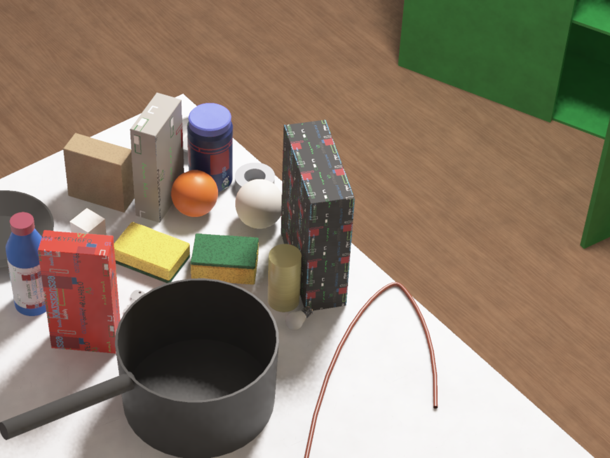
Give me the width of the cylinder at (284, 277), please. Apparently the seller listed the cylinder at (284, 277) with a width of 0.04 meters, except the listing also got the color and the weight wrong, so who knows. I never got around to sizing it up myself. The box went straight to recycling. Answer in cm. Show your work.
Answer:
Depth ≈ 192.9 cm
Opposite edges: (268, 277), (299, 278)
Size in the image = √((299 − 268)² + (278 − 277)²) = 31 px
Focal length ≈ 1460 px
Physical size = depth × size in the image / focal length = 192.9 × 31 / 1460 = 4.1 cm
